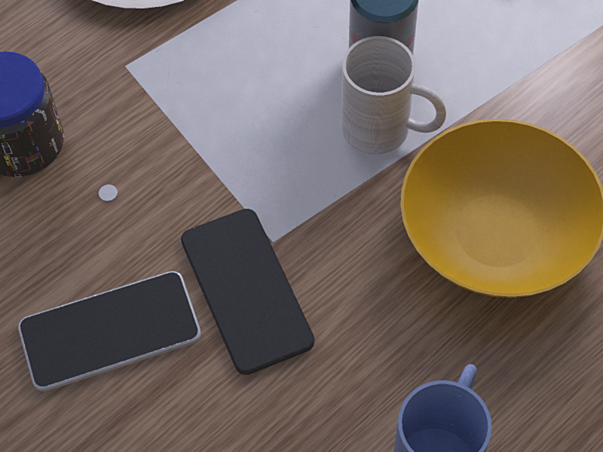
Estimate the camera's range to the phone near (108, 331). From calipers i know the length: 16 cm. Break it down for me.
Actual size ≈ 16.0 cm (your figure)
Endpoints: (26, 357), (191, 303)
Size in pixels = √((191 - 26)² + (357 - 303)²) = 174 px
Focal length ≈ 1270 px
Depth = focal length × actual size / size in pixels = 1270 × 16.0 / 174 = 116.8 cm
